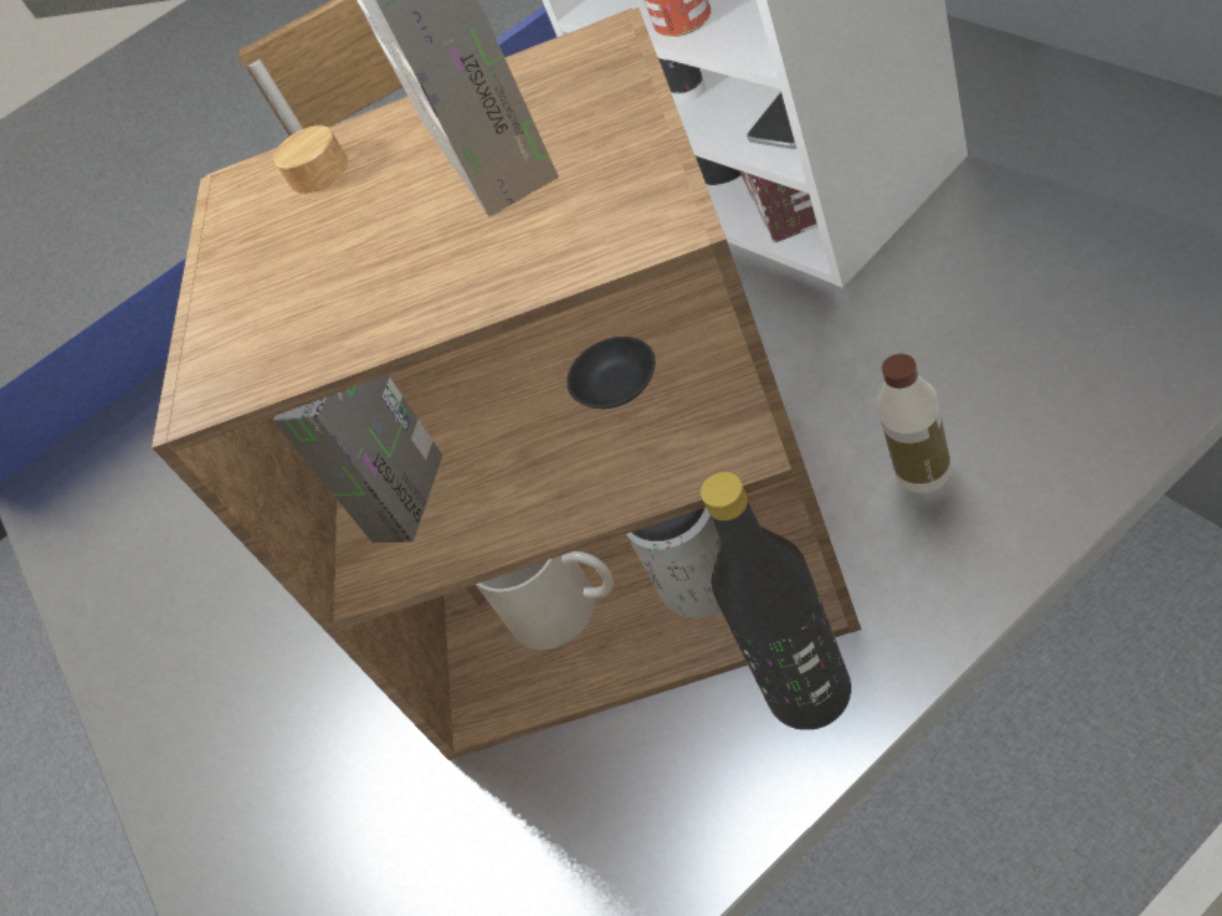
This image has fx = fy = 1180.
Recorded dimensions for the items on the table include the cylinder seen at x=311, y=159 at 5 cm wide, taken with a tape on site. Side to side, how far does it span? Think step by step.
True span ≈ 5.0 cm (your figure)
Answer: 5.0 cm
